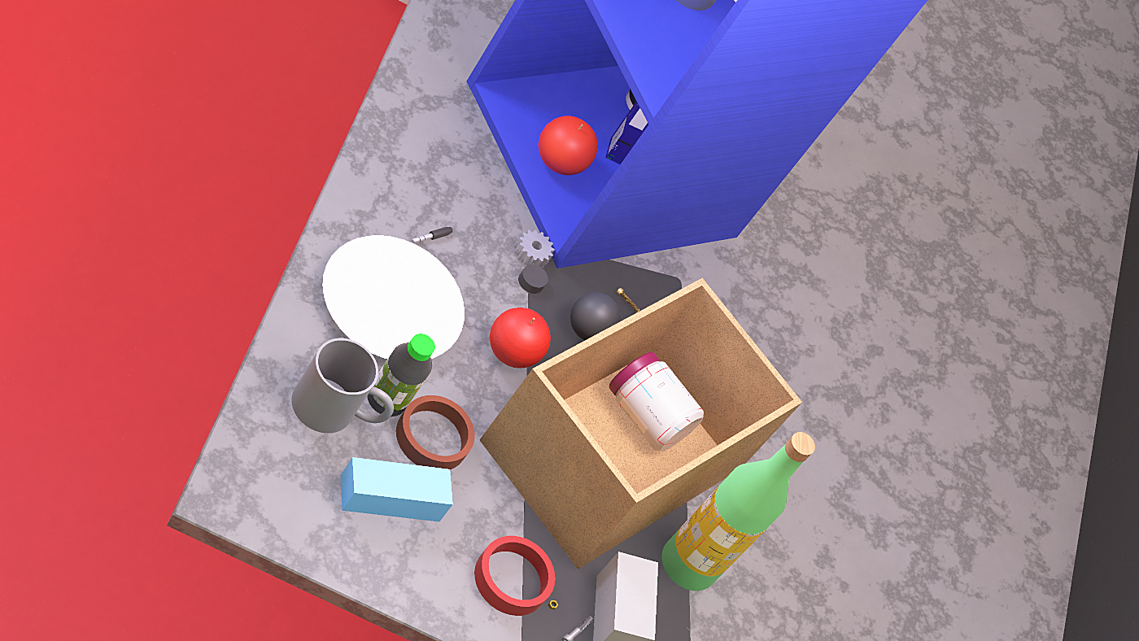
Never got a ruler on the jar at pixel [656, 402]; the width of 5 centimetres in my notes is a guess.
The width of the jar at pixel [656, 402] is 8 centimetres.
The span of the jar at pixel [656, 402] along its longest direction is 11 centimetres.
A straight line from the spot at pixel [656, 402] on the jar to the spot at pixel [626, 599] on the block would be 29 centimetres long.
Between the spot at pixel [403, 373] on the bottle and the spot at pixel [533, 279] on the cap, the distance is 32 centimetres.
